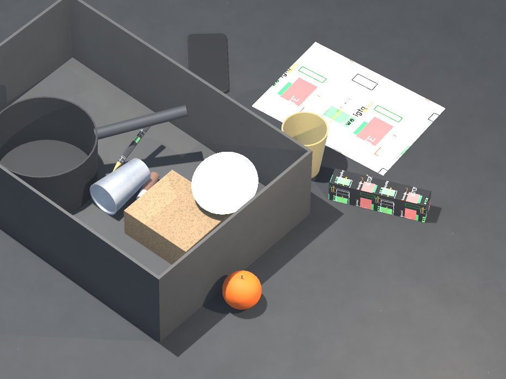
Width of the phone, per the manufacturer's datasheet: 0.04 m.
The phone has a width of 0.04 m.
